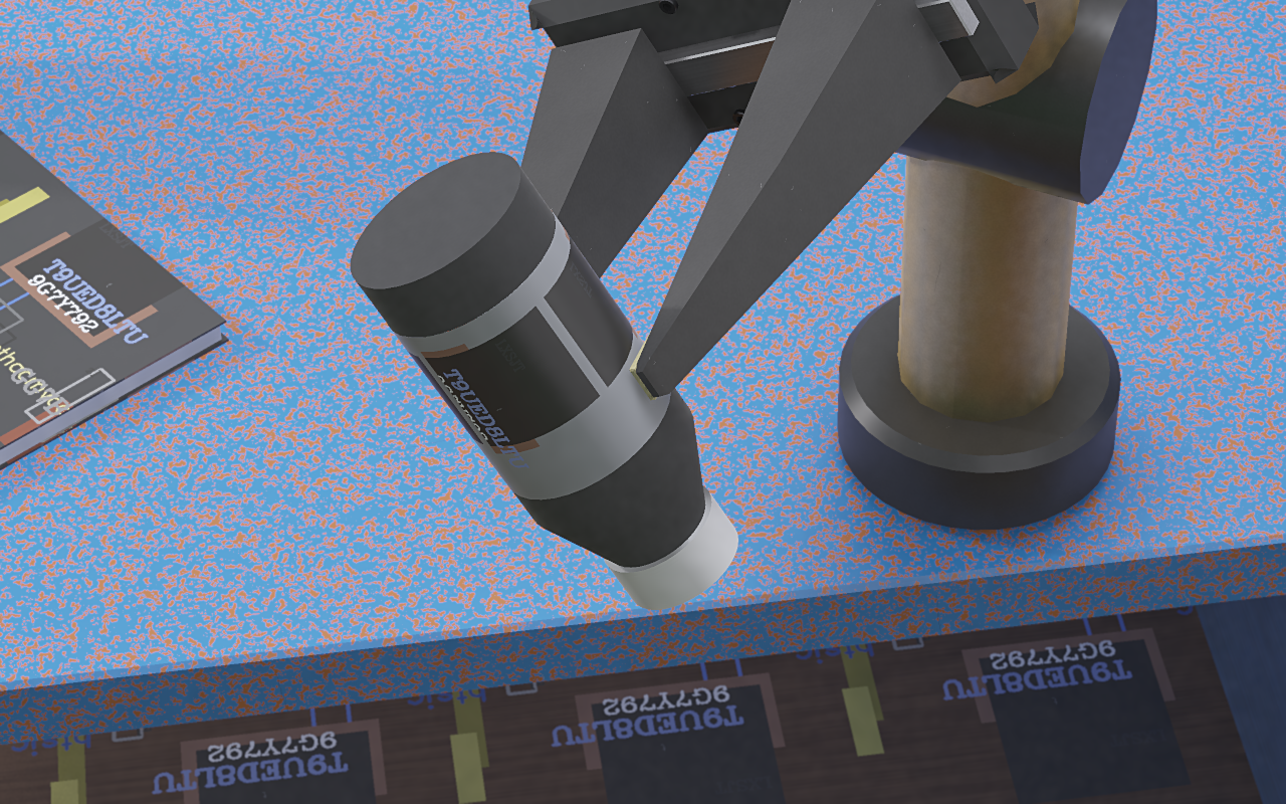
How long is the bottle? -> Around 11.9 centimetres.
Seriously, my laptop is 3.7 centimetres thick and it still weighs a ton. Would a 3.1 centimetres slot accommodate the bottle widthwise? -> No.
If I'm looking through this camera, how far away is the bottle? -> Around 79.9 centimetres.
